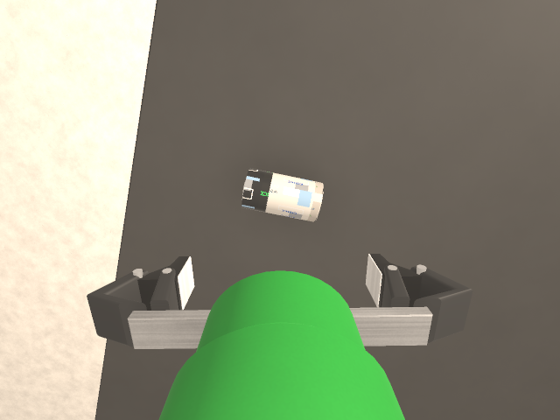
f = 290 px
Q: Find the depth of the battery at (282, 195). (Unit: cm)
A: 22.4 cm
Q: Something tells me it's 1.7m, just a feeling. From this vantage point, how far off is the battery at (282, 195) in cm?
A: 22.4 cm
